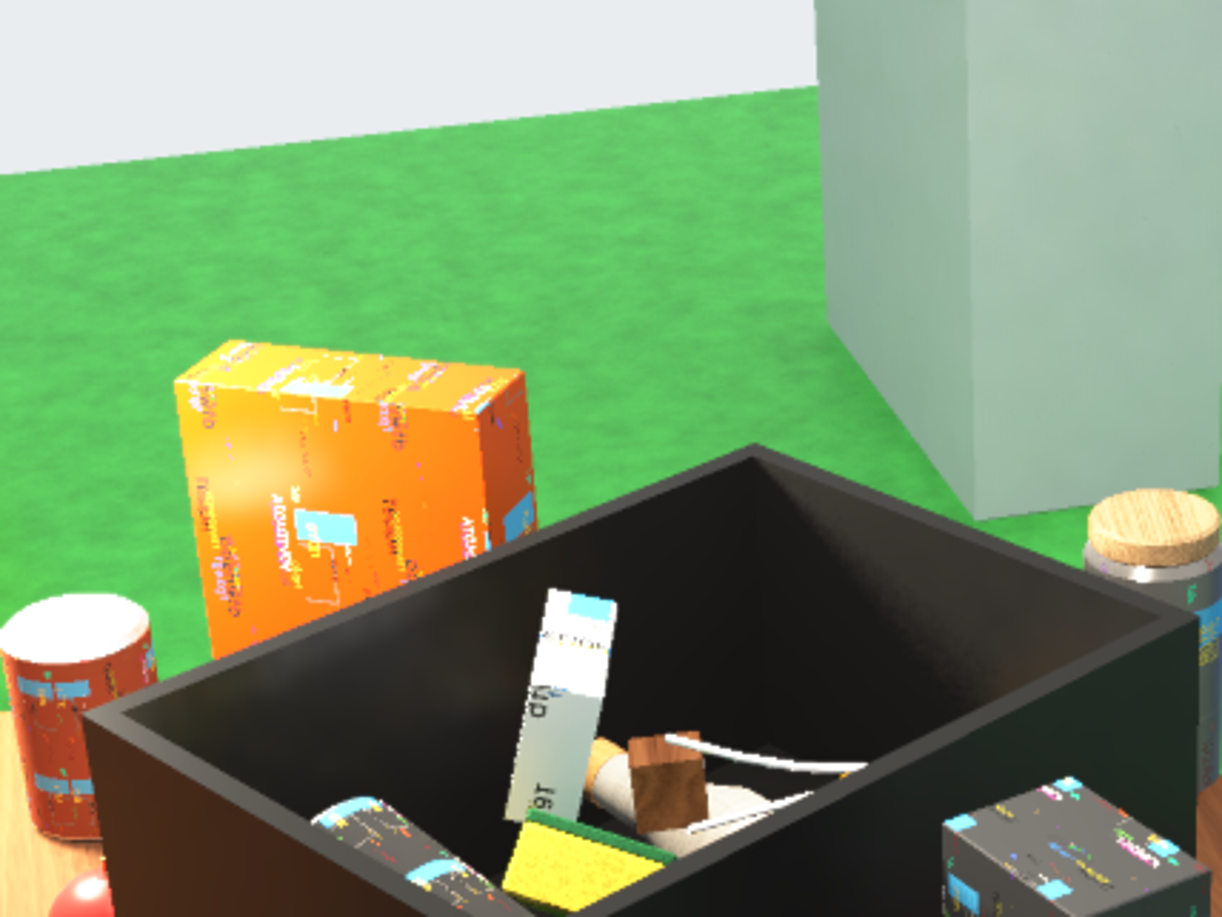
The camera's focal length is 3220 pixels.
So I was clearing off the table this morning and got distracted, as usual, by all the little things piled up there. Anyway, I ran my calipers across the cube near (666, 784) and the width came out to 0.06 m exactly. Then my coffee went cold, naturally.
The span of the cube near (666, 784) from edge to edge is 0.06 m.
